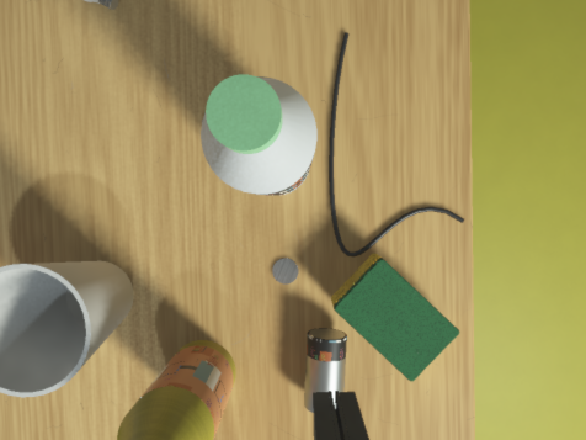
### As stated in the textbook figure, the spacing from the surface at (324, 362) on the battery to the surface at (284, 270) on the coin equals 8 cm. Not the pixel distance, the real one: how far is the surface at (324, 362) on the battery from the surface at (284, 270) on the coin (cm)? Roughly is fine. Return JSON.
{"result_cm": 8}

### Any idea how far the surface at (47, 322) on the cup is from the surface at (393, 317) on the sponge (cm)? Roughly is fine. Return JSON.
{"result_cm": 27}

